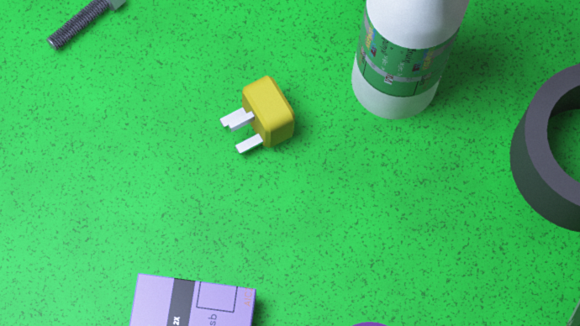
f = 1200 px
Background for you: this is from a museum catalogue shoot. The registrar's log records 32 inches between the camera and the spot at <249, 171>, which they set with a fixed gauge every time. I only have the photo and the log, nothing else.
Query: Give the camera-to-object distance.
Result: 32 inches
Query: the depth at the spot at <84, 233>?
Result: 31.3 inches
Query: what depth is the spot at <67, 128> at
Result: 32.3 inches
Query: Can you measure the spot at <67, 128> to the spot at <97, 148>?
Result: 1 inch
